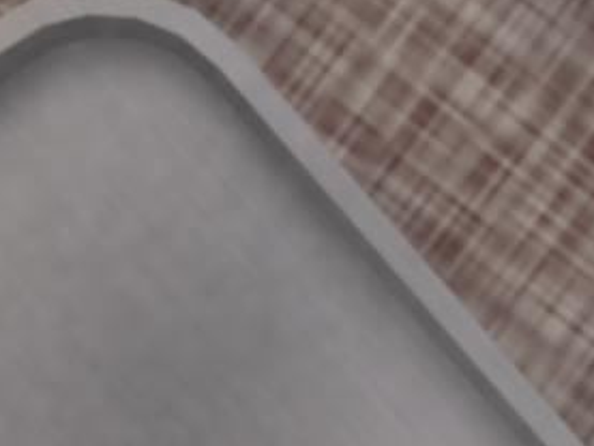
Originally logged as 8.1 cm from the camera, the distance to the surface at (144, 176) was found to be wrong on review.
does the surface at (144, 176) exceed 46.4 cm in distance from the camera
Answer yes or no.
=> No
